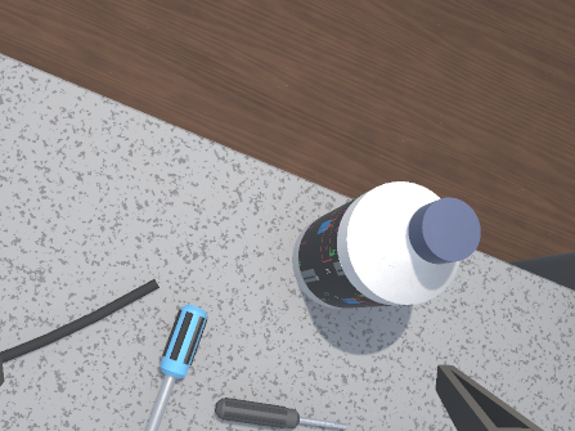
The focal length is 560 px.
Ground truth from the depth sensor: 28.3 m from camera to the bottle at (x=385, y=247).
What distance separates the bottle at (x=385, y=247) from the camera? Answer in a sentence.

It looks closer to 28.3 cm, so I'd double-check that 28.3 m.

